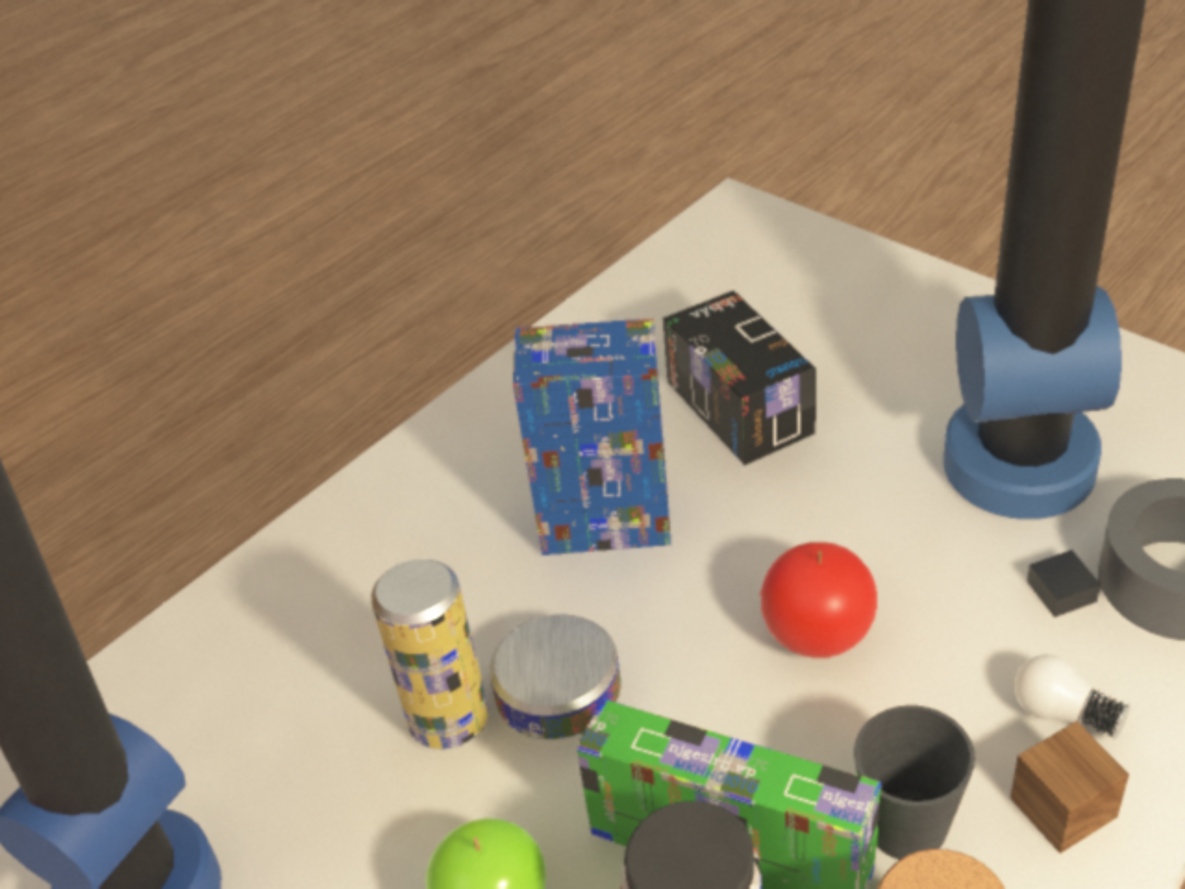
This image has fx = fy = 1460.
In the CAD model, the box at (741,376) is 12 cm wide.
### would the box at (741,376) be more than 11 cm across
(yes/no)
yes

